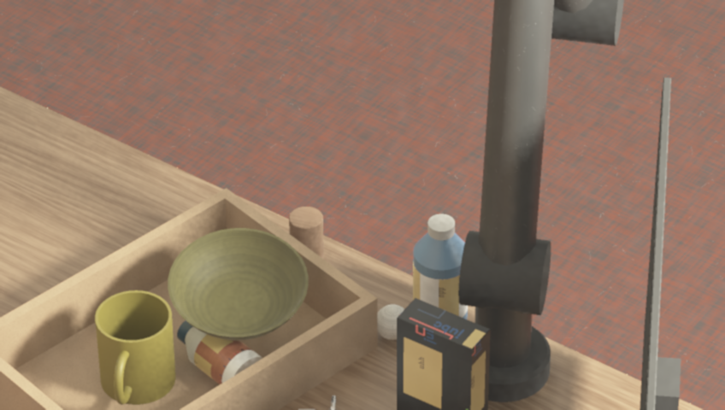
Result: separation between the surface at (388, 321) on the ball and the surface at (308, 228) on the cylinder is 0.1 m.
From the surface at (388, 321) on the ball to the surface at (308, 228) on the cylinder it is 0.1 m.
